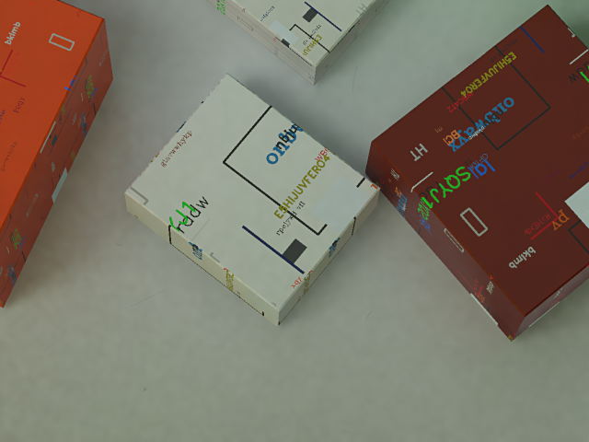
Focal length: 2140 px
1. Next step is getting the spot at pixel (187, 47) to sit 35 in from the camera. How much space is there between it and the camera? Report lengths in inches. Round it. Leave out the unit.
39
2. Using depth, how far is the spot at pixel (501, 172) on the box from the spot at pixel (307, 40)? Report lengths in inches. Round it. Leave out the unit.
4
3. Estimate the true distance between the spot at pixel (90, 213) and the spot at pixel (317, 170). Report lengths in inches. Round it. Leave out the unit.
4
